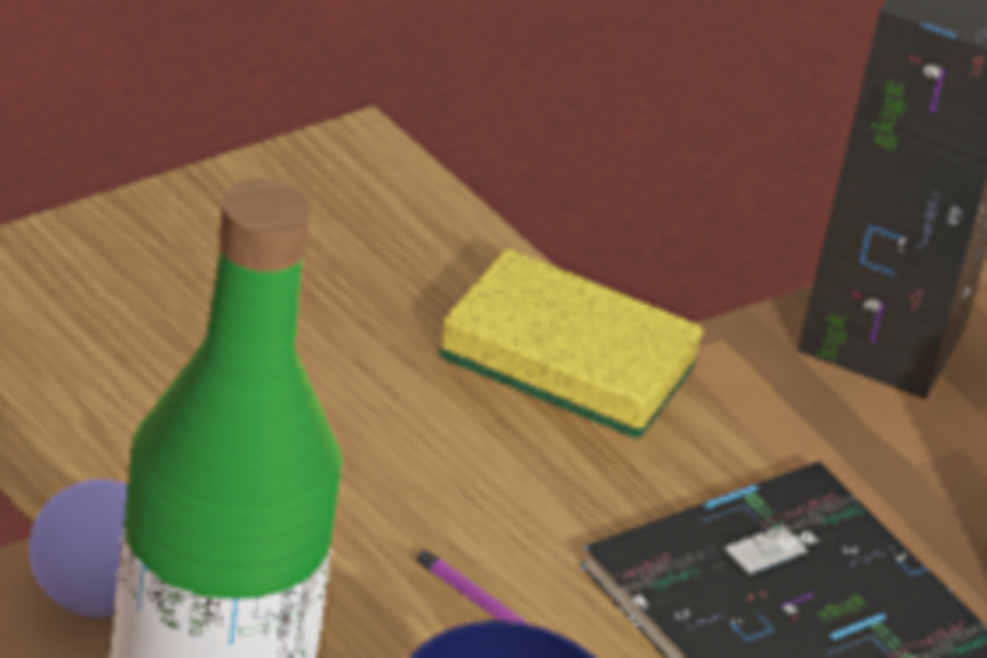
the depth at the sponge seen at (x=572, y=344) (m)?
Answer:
1.63
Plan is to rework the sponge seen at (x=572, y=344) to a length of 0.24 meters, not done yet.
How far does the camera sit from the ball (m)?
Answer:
1.43
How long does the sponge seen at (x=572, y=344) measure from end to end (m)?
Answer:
0.11
